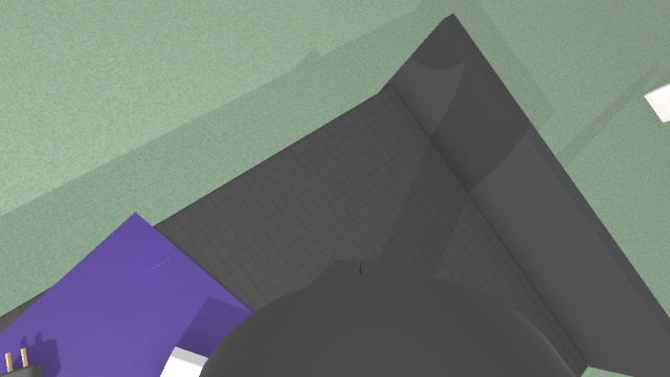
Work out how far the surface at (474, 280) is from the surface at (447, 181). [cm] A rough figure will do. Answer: Approx. 16 cm
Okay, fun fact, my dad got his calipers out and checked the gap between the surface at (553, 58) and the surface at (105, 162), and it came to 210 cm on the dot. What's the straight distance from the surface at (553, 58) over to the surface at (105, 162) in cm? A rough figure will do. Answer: 210 cm
